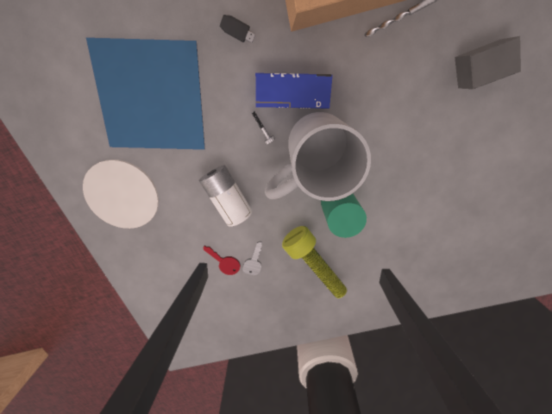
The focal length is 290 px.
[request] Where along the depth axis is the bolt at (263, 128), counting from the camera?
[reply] 297 mm
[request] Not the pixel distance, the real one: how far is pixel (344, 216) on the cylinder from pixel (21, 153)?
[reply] 1459 mm
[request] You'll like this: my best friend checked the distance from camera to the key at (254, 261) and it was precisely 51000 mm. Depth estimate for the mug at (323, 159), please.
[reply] 314 mm
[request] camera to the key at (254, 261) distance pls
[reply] That 51000 mm doesn't fit this picture. I'd estimate 371 mm.
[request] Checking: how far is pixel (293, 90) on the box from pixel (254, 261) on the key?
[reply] 213 mm
